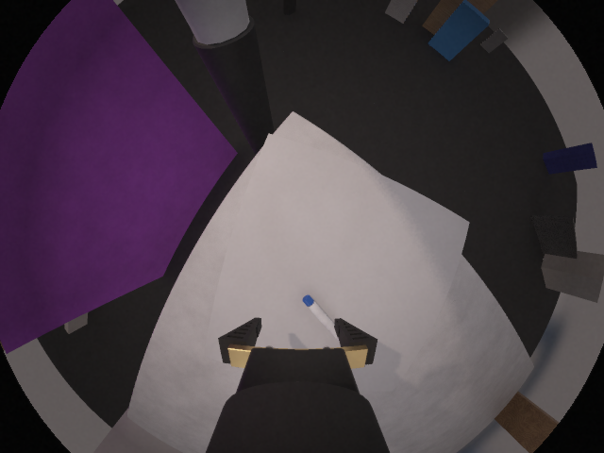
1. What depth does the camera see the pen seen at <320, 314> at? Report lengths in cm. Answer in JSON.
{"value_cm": 19.3}
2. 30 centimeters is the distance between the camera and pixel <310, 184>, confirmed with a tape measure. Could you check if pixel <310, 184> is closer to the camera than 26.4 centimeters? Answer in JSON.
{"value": false}
